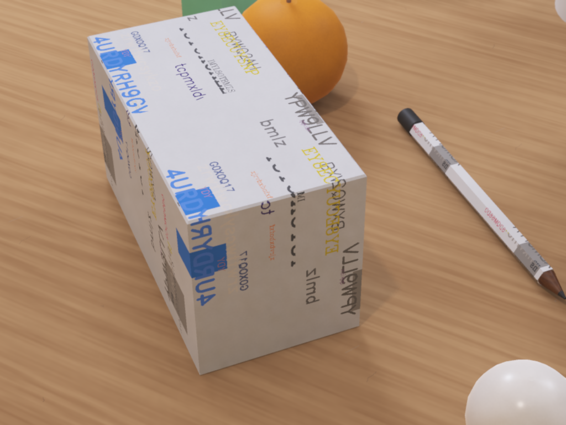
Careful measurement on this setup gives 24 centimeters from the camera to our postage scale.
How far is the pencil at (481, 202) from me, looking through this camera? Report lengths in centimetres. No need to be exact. 49 centimeters
